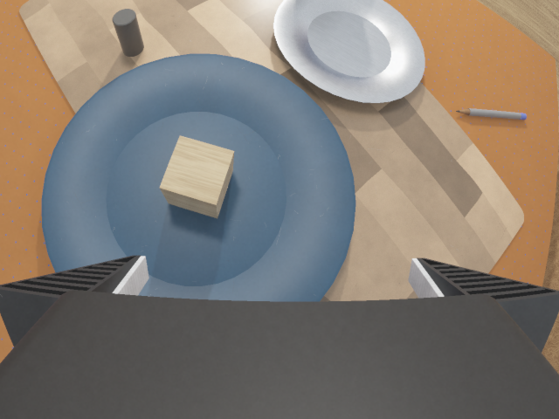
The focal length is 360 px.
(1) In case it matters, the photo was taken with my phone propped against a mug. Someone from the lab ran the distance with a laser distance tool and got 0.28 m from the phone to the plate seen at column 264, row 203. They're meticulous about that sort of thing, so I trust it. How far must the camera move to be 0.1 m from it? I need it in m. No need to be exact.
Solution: 0.18 m.
